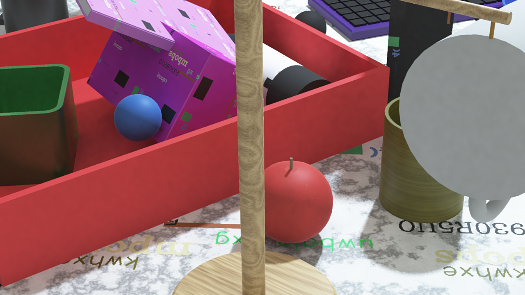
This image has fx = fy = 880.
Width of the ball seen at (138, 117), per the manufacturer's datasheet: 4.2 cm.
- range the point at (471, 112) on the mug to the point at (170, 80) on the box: 40.4 cm
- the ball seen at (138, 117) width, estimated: 4.2 cm
